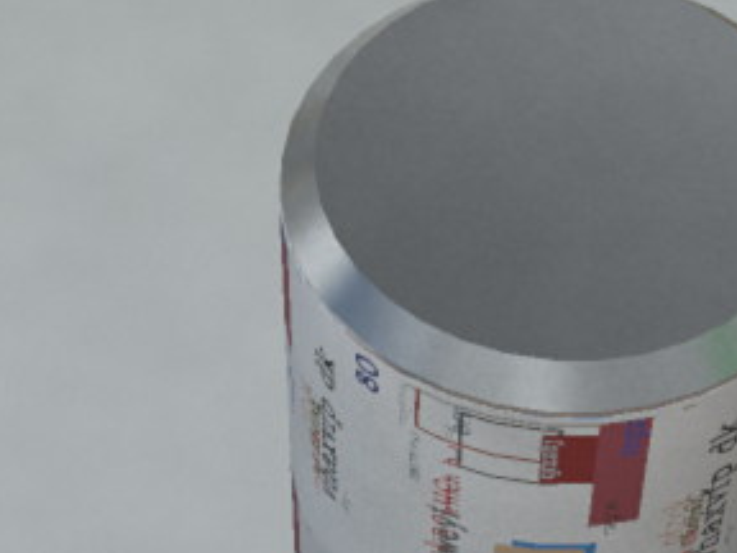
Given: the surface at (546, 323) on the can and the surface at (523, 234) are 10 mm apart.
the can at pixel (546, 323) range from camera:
234 mm
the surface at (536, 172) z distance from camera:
244 mm
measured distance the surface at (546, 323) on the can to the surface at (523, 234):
10 mm
